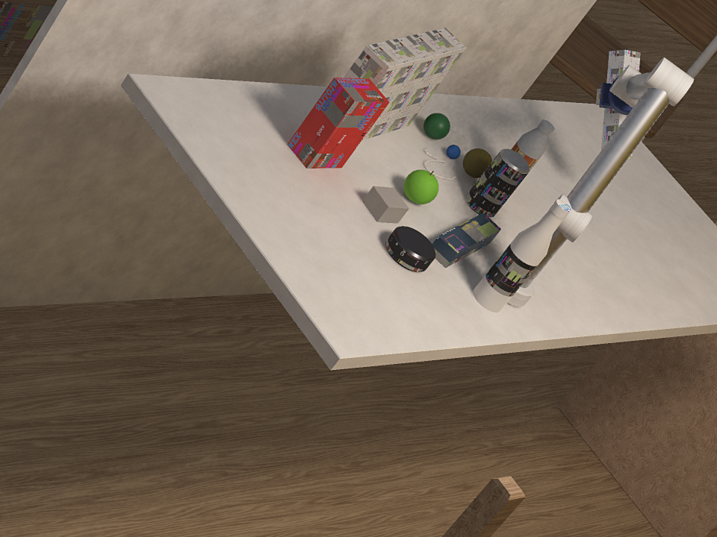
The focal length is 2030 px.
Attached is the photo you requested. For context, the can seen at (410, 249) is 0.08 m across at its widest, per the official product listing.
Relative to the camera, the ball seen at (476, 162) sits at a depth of 3.7 m.
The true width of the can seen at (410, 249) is 0.08 m.
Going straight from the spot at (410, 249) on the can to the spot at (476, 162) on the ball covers 0.43 m.
